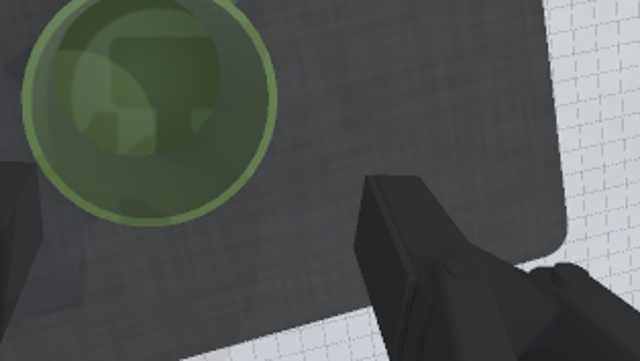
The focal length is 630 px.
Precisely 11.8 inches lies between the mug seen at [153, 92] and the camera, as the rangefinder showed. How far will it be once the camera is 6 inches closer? 5.8 inches
